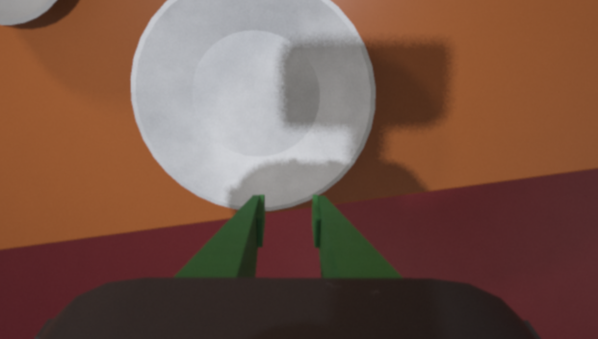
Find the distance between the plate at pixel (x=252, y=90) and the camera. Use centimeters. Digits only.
26.7

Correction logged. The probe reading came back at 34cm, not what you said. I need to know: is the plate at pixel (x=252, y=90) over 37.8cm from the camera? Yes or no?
No.

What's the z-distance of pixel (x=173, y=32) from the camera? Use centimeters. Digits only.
30.6

